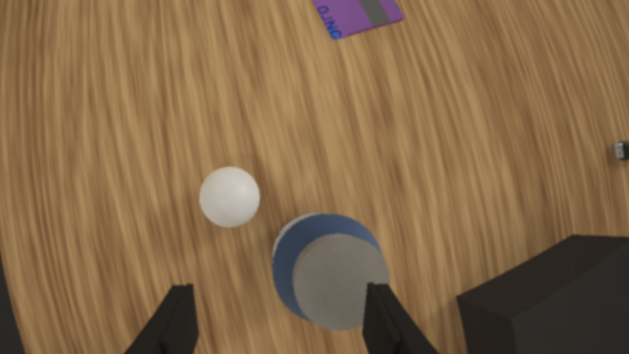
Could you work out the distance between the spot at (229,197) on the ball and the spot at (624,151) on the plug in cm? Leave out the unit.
31
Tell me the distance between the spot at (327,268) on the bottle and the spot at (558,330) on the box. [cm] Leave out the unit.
14.4
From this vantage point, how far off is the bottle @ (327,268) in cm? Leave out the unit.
10.9
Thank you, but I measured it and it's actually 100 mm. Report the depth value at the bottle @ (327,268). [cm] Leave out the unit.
10
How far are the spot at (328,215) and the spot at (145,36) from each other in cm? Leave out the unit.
15.5
